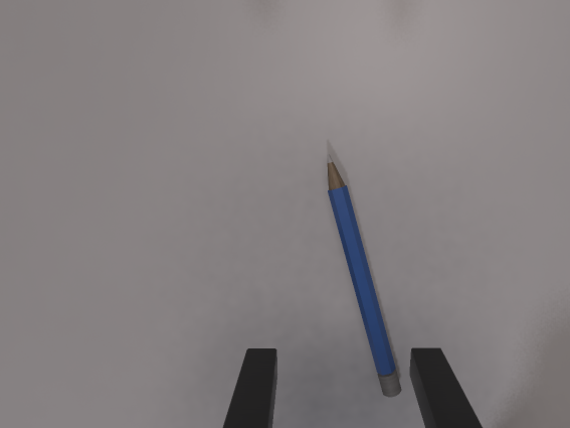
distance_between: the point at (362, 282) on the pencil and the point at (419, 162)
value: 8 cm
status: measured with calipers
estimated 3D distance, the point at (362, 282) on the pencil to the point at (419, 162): 8 cm
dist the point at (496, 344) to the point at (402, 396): 7 cm
